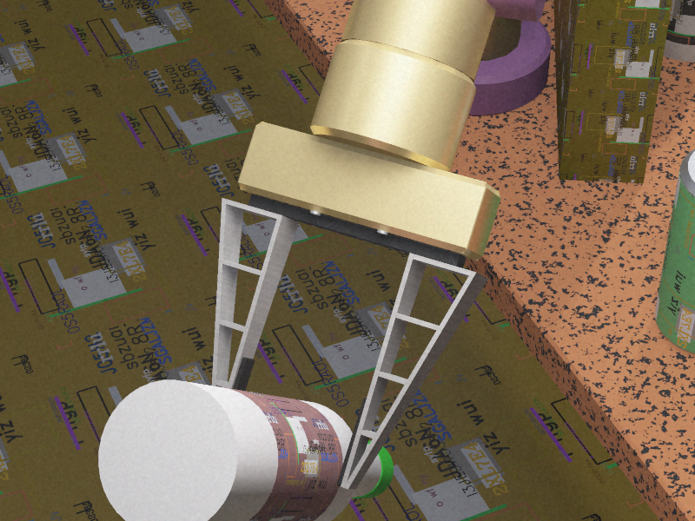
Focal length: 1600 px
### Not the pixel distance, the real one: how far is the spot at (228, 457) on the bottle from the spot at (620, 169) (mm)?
549 mm

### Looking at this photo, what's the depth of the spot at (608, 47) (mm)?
1024 mm

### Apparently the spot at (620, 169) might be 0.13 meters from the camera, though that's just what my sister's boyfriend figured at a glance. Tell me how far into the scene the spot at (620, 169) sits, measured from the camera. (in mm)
1089 mm

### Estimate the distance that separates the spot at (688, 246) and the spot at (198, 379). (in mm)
1300 mm

